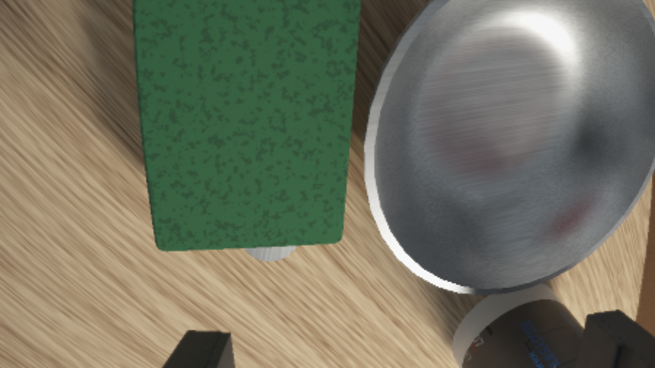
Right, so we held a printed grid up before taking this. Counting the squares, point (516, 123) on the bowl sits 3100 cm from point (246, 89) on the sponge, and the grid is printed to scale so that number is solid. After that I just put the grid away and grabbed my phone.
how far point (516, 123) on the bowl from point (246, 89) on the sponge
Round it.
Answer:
That 3100 cm doesn't fit this picture. I'd estimate 11 cm.
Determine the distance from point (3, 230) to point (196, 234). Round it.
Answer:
around 9 cm
